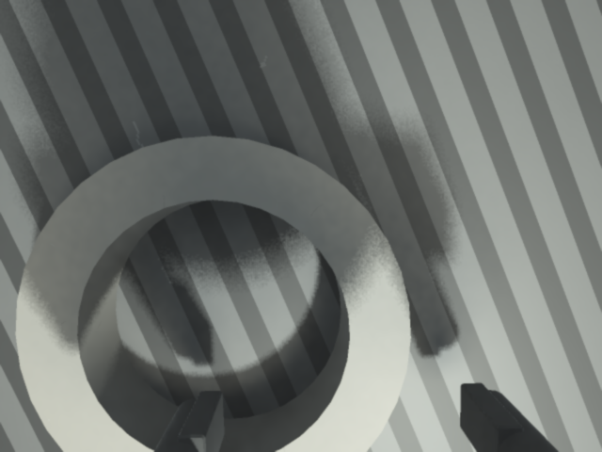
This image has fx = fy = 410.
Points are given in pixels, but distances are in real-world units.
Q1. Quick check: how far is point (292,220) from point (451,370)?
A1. 0.08 m

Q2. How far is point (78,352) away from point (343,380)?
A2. 0.075 m

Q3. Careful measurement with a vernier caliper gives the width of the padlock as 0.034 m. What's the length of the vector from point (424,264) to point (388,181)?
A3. 0.03 m

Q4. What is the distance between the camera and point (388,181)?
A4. 0.134 m

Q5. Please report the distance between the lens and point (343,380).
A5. 0.115 m

